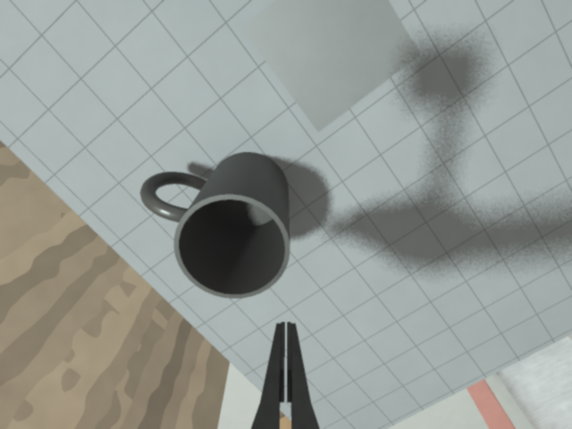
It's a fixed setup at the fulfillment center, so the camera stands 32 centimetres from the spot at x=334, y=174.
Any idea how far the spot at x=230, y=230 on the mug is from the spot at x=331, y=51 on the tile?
16 centimetres.

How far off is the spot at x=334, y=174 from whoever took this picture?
32 centimetres.

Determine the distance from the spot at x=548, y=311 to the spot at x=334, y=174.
25.6 centimetres.

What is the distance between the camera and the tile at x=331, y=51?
28.2 centimetres.

